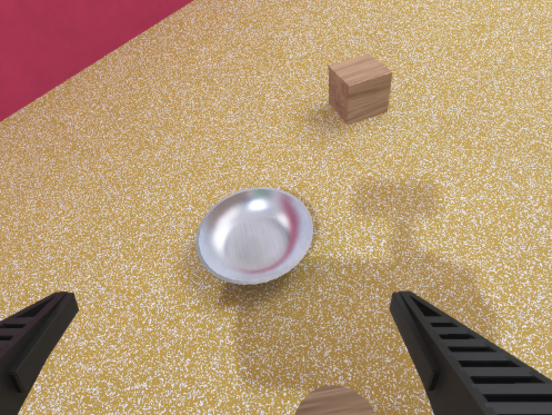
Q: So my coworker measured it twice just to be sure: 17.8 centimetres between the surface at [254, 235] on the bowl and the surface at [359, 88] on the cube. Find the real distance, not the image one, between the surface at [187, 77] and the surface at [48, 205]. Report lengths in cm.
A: 25.2
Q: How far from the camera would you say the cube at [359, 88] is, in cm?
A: 33.6
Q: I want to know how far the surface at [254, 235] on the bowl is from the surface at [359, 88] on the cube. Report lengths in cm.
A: 17.8
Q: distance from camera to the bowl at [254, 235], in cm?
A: 28.3
